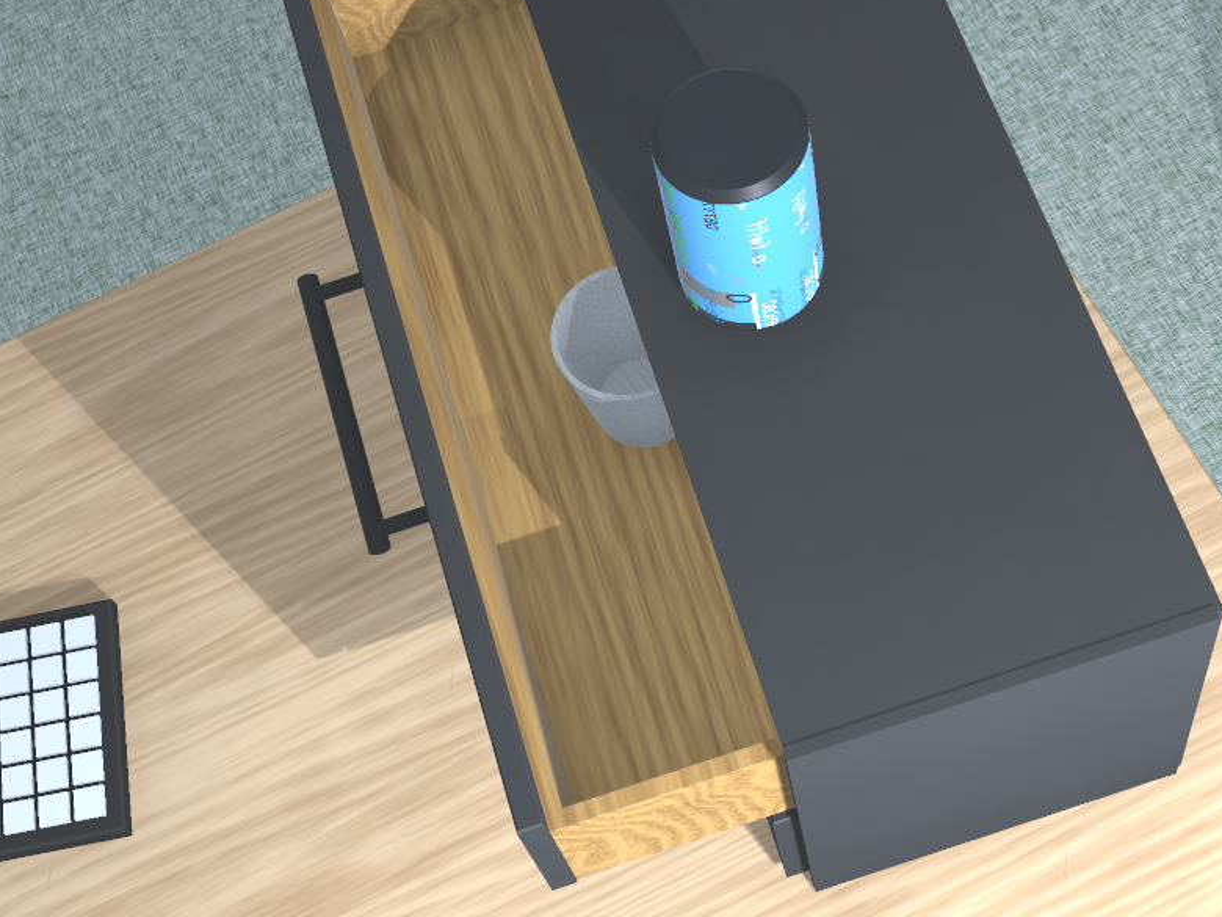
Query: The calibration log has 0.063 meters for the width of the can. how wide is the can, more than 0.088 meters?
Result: No.
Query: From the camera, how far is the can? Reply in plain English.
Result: The camera is 0.951 meters from the can.
